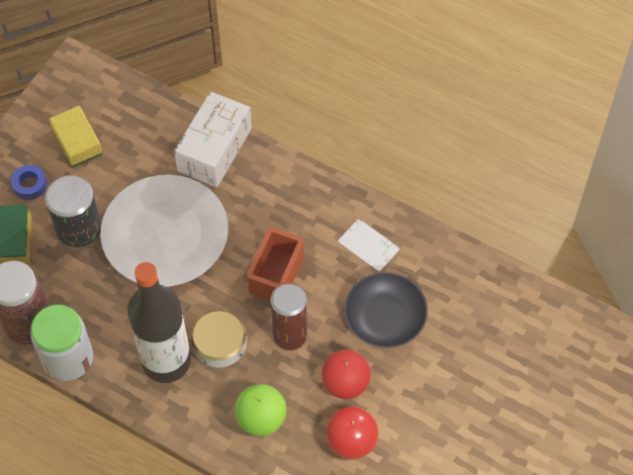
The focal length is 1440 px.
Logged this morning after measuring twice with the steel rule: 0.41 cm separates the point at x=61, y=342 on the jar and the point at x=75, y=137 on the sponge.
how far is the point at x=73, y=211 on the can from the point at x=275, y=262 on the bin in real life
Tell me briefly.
It comes to 0.33 meters.
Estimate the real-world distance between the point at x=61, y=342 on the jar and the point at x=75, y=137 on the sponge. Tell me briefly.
That 0.41 cm doesn't fit this picture. I'd estimate 0.41 meters.
